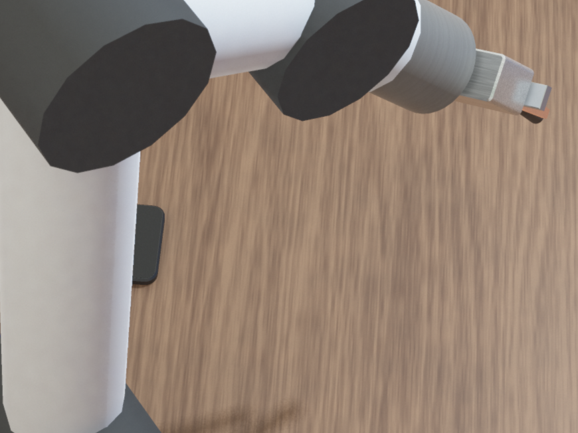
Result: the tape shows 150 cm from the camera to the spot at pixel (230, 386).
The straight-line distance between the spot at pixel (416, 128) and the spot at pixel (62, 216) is 65.6 cm.
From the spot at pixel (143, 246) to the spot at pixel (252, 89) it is 17.8 cm.
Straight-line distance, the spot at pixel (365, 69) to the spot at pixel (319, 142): 47.8 cm.
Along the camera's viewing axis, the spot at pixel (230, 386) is 150 cm out.
